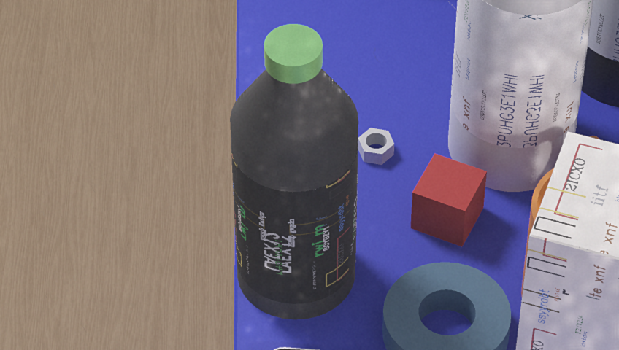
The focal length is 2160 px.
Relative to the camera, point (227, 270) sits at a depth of 85 in.
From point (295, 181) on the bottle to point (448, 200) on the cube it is 5 in.
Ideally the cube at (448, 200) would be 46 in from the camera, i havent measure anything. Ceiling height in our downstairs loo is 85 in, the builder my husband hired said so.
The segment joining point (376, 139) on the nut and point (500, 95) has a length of 4 in.
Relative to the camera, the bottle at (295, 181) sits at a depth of 45 in.
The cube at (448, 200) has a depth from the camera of 49 in.
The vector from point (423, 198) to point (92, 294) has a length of 37 in.
